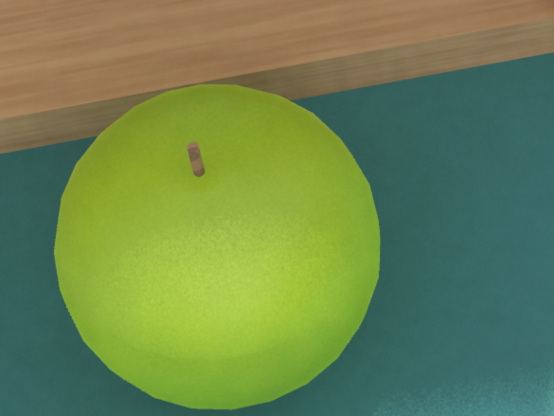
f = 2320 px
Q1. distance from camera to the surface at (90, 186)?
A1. 0.495 m

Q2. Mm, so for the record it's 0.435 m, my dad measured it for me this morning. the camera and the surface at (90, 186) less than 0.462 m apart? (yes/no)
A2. yes

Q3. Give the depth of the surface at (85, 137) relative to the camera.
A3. 0.501 m

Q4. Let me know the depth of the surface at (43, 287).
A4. 0.484 m

